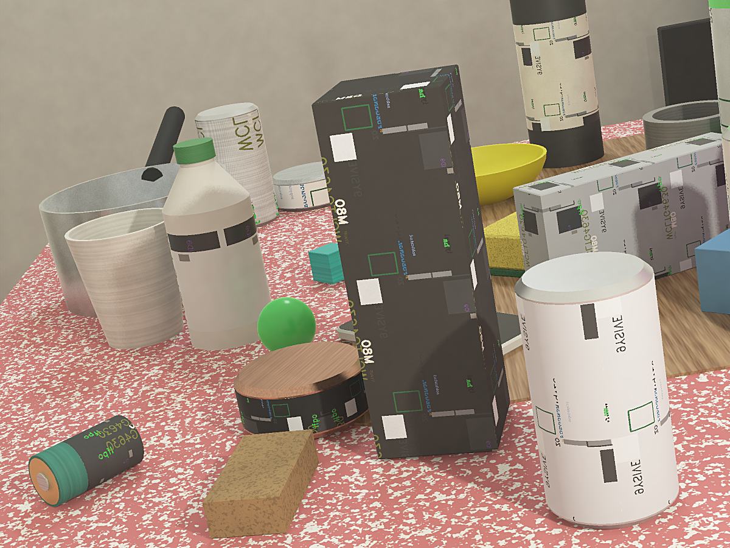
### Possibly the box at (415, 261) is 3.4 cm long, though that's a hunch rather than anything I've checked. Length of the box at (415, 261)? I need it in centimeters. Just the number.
21.5

